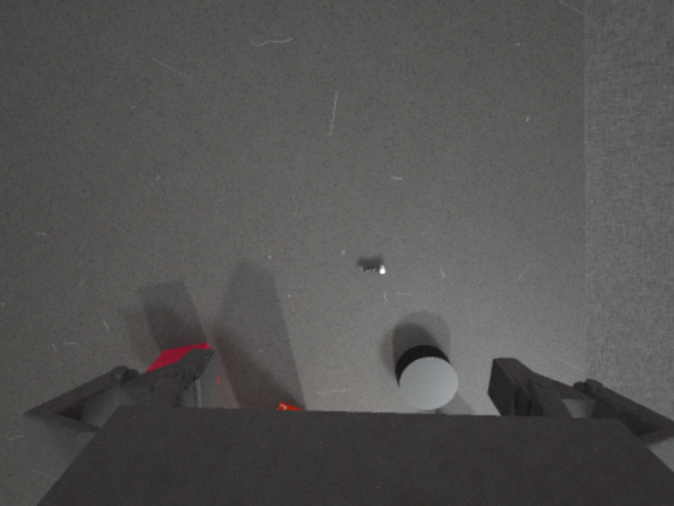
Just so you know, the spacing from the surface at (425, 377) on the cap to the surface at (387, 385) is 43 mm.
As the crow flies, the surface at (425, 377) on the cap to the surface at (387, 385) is 43 mm.
